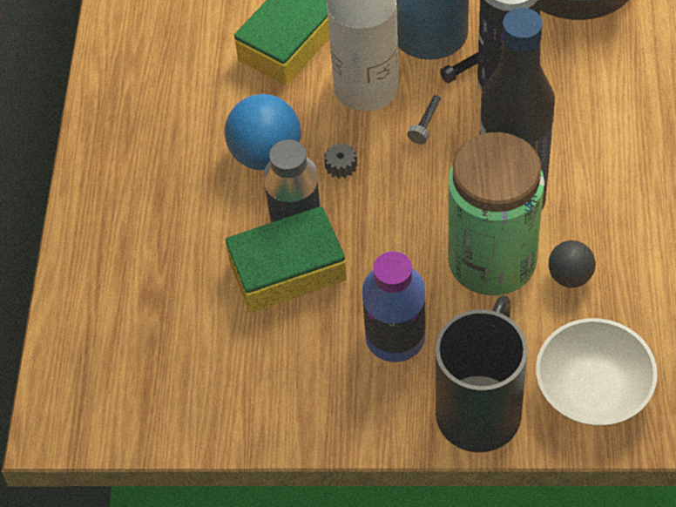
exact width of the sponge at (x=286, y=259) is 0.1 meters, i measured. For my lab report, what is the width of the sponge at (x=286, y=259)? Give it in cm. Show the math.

Actual span = 10.0 cm (your figure)
Answer: 10.0 cm
